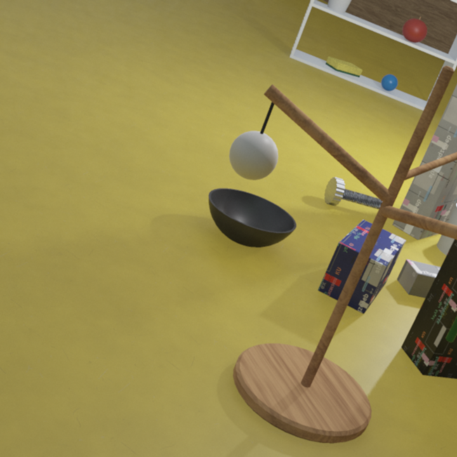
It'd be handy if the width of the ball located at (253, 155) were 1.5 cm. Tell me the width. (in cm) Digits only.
4.1

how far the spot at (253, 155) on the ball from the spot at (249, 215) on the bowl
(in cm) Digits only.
45.2

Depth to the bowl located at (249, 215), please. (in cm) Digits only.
111.4

